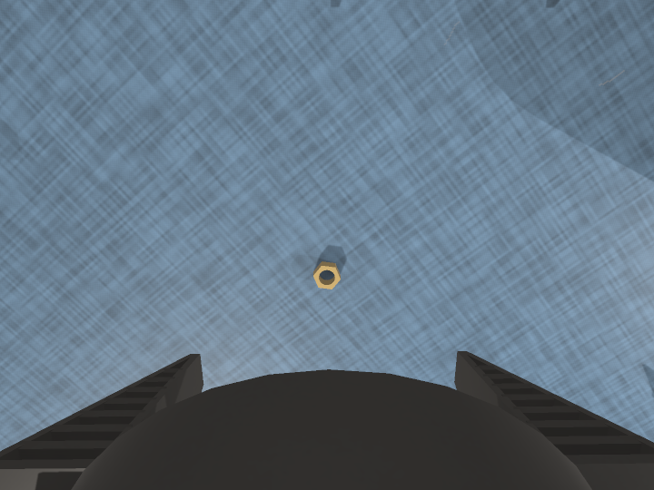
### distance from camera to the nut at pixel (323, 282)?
about 7.1 inches

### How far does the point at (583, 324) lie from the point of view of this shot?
about 7.5 inches

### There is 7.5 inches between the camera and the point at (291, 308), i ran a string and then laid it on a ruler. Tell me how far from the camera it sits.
7.5 inches

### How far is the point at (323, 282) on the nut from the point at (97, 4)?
about 5.1 inches

